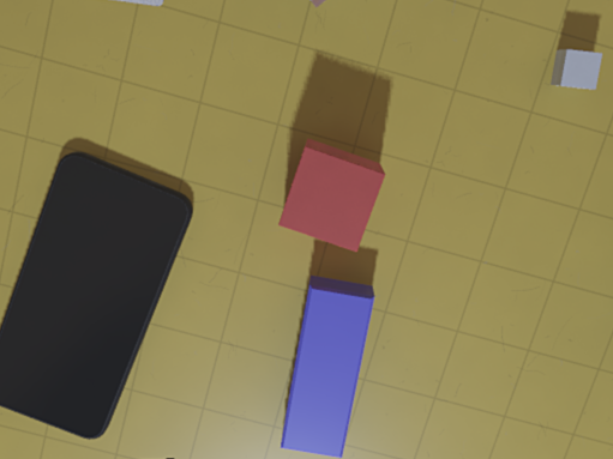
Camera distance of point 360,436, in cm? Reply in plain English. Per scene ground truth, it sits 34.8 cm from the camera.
According to the information above, 34.8 cm.
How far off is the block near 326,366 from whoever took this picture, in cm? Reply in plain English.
Depth: 32.2 cm.
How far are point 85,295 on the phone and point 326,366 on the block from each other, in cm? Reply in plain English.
I get 11.1 cm.
